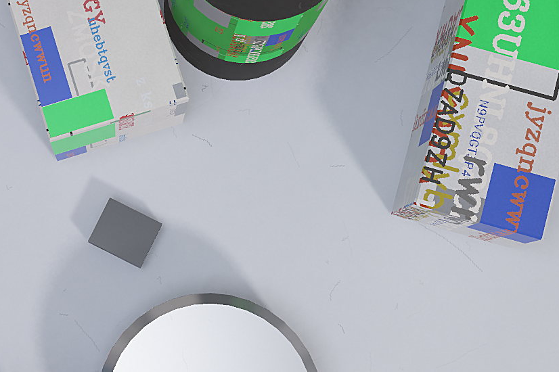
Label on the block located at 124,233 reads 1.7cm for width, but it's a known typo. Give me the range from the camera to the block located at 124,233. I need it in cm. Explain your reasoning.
Real size ≈ 2.3 cm
Endpoints: (99, 220), (151, 246)
Size in pixels = sqrt((151 - 99)^2 + (246 - 220)^2) = 58 px
Focal length ≈ 1490 px
Distance = focal length * real size / size in pixels = 1490 * 2.3 / 58 = 59.1 cm
